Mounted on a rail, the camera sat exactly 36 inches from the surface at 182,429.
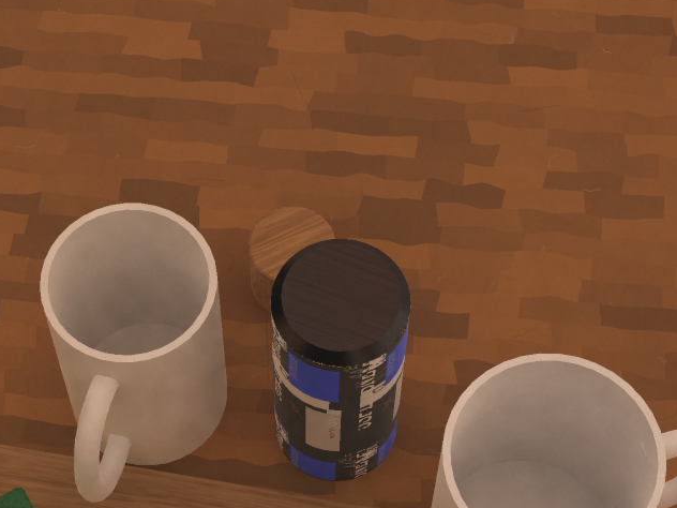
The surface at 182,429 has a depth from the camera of 36 inches.
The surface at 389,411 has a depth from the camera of 34.9 inches.
